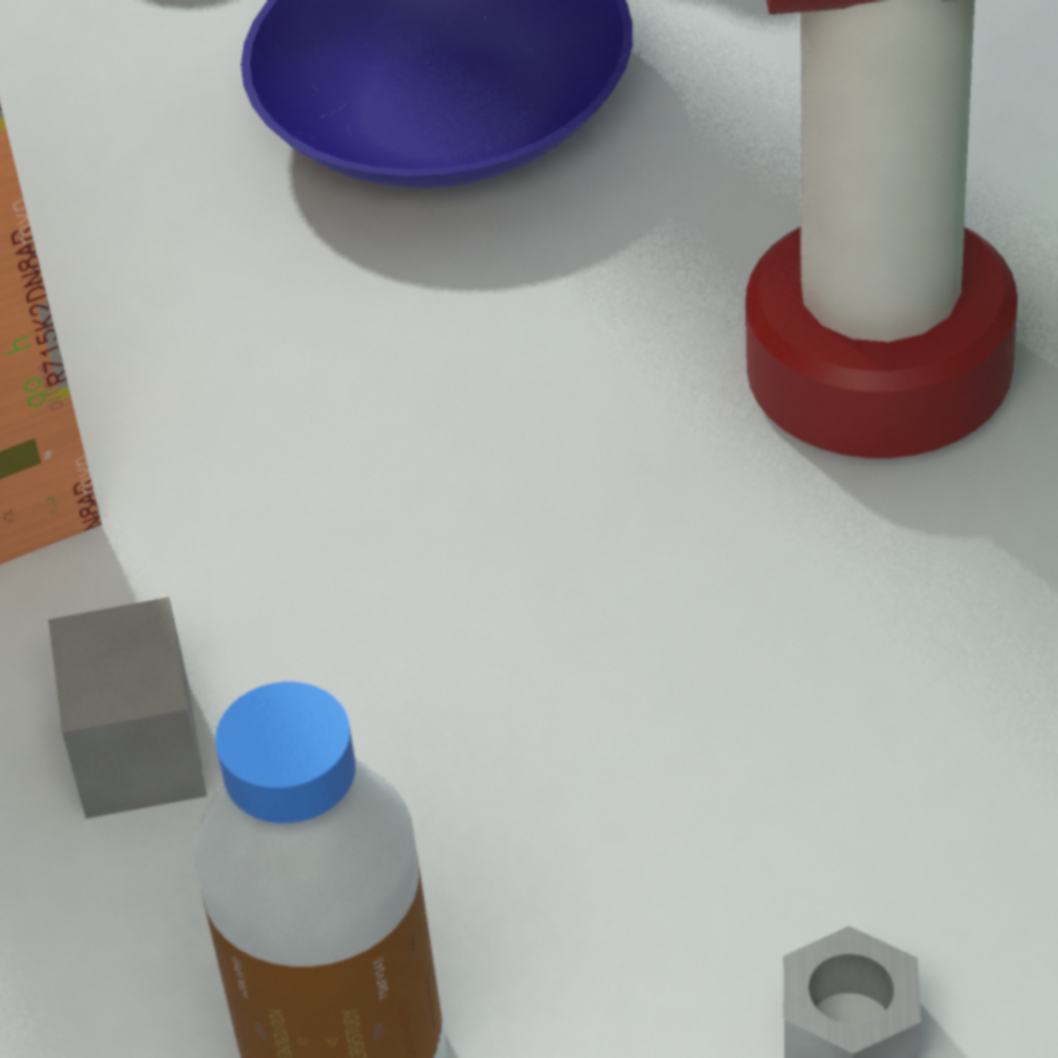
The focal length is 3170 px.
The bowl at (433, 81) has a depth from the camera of 1039 mm.
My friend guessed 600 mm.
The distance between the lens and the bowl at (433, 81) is 1039 mm.
